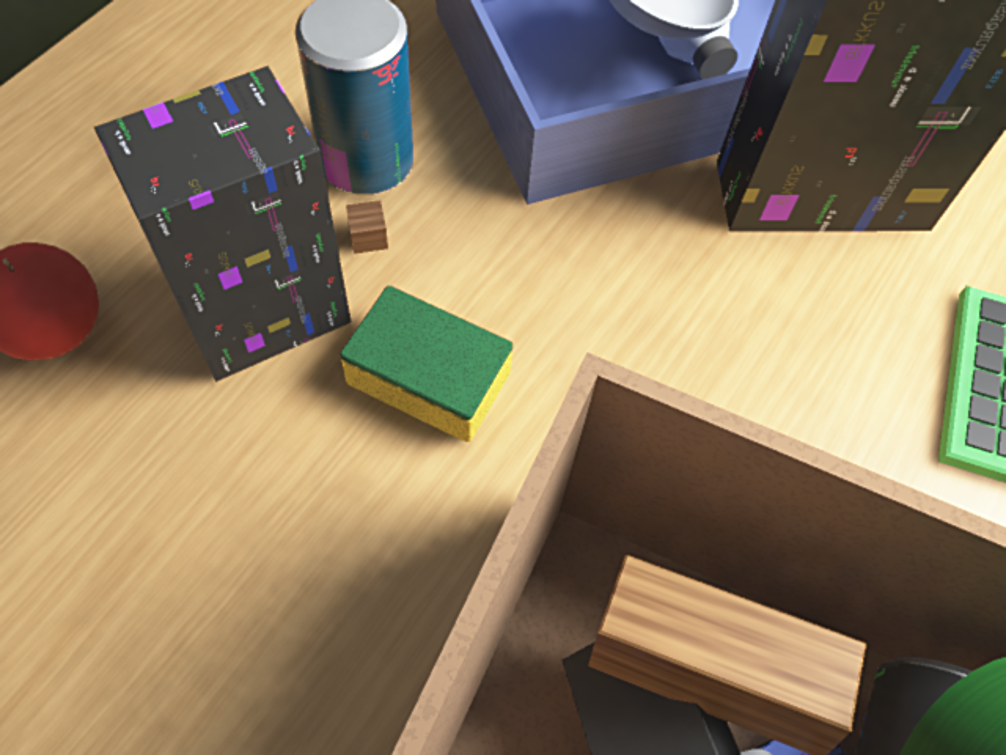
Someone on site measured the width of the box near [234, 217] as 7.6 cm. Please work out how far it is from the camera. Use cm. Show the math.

Actual span ~ 7.6 cm, as given
Opposite edges: (155, 254), (325, 179)
Apparent span = sqrt((325 - 155)**2 + (254 - 179)**2) = 186 px
Focal length ~ 950 px
Depth = focal length * actual span / apparent span = 950 * 7.6 / 186 = 38.8 cm
